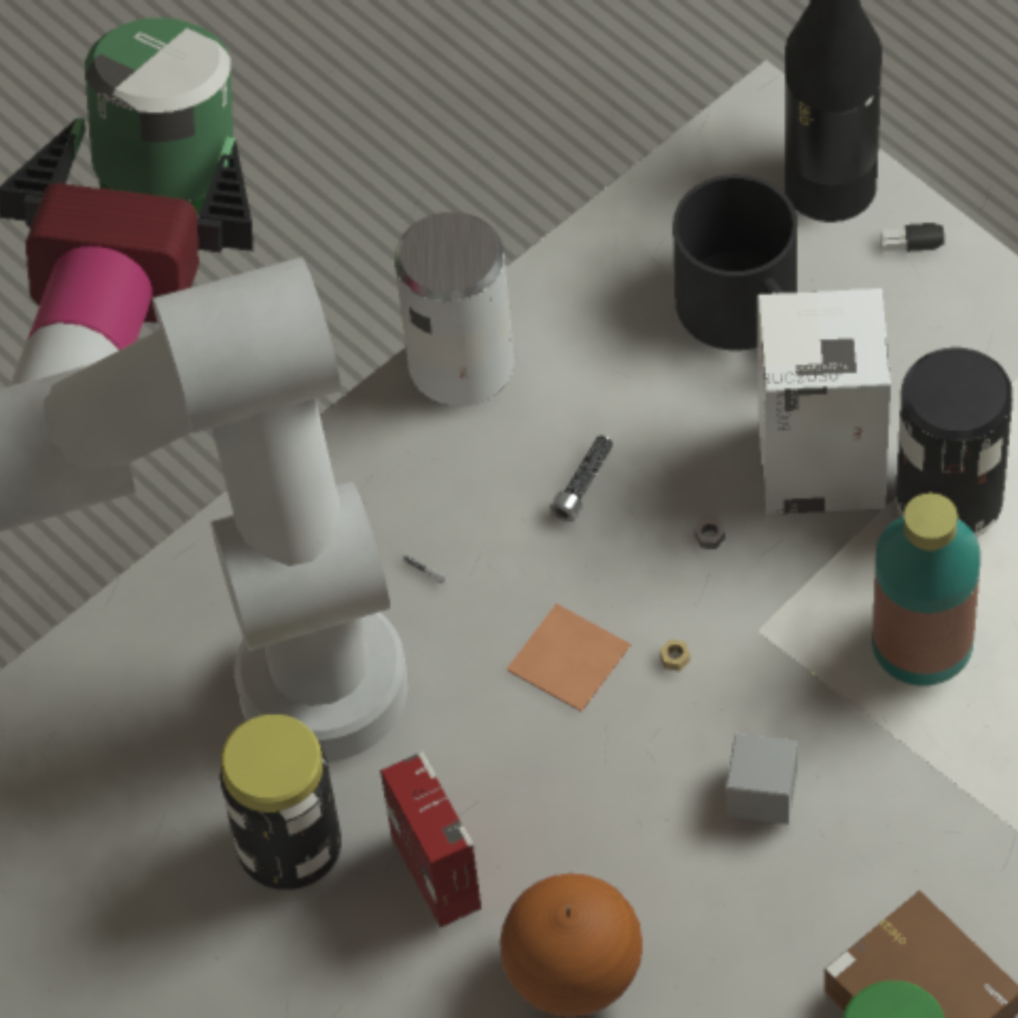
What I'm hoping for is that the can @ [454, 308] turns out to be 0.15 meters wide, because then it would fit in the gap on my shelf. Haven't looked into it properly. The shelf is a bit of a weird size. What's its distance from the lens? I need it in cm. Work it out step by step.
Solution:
Actual size ≈ 6.4 cm
Opposite edges: (402, 314), (507, 303)
Apparent size = √((507 − 402)² + (314 − 303)²) = 106 px
Focal length ≈ 4030 px
Depth = focal length × actual size ÷ apparent size = 4030 × 6.4 ÷ 106 = 243.3 cm
